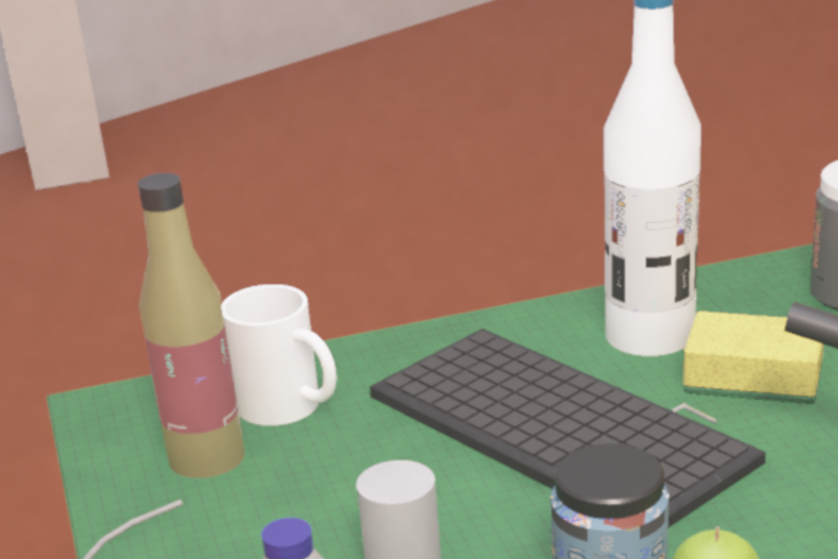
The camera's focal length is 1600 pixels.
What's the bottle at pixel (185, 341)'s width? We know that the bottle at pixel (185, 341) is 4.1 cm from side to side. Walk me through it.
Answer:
Real span ≈ 4.1 cm, as given
So the width is 4.1 cm.
